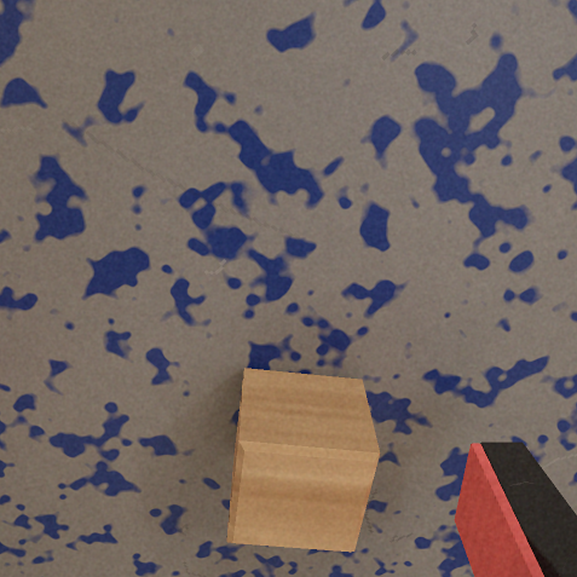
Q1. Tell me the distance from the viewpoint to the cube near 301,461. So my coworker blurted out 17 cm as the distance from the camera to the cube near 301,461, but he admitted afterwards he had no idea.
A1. roughly 9 cm

